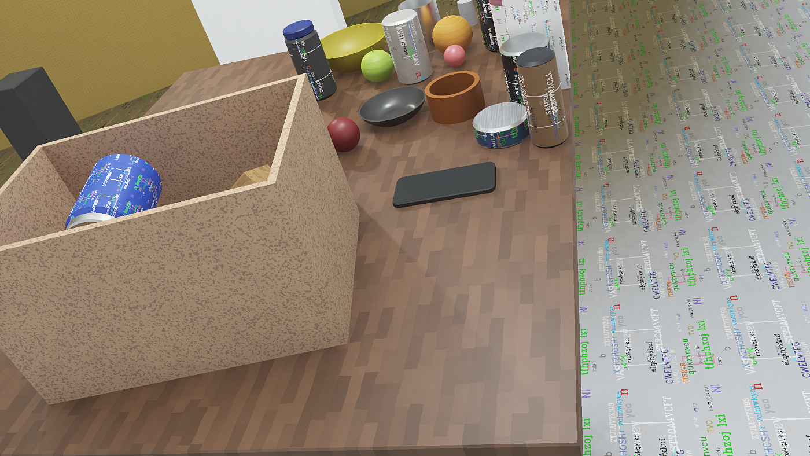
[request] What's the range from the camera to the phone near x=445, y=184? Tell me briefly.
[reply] 38.8 inches or so.
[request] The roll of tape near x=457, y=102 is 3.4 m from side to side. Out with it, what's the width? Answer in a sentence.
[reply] Roughly 3.4 inches. The 3.4 m figure must have the wrong number or unit.
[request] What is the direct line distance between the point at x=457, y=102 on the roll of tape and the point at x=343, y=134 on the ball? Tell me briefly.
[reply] Somewhere around 7.4 inches.
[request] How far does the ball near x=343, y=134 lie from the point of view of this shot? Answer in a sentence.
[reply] It's 44.3 inches away.
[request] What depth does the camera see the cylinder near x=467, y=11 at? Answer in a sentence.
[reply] That's 56.8 inches.
